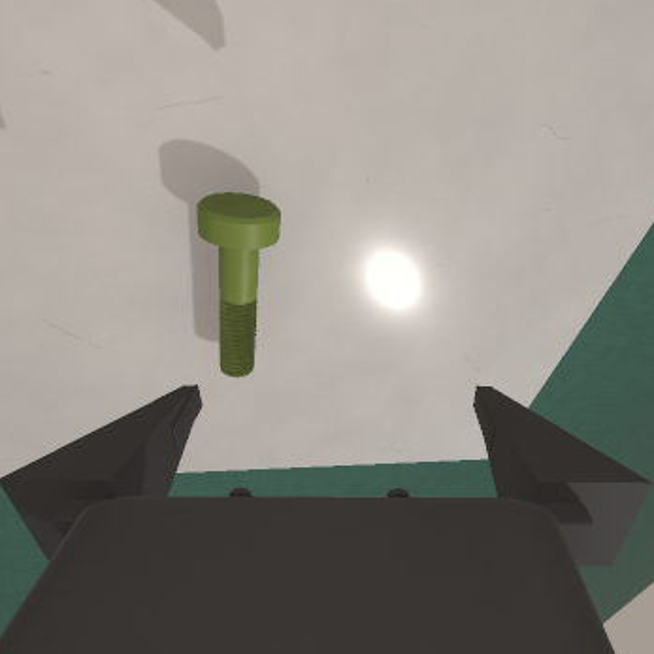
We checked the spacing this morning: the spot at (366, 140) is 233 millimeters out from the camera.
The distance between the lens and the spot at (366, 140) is 233 millimeters.
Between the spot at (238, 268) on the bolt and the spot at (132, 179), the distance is 66 millimeters.
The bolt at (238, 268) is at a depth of 226 millimeters.
